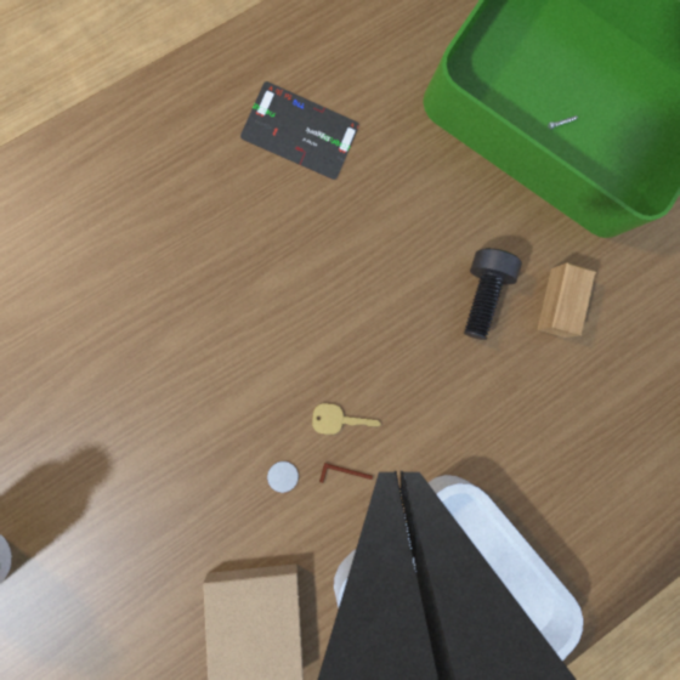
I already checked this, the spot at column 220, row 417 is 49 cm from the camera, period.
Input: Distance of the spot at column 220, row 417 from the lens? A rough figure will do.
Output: I'll go with the given 49 cm.
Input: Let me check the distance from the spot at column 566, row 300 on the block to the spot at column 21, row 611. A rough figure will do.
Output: 57 cm
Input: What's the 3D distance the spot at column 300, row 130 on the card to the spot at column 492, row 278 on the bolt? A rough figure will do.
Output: I get 24 cm.
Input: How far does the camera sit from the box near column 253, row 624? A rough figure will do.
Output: The depth is 46 cm.
